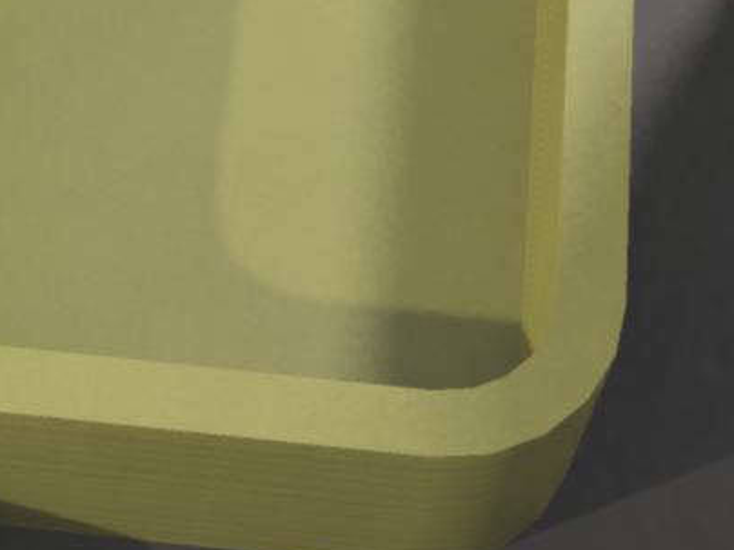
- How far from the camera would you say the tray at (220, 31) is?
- around 0.32 m
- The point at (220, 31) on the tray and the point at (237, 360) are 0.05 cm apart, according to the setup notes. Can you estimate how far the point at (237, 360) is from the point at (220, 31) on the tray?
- I think there's been a mix-up: it looks like 0.05 m, not 0.05 cm.
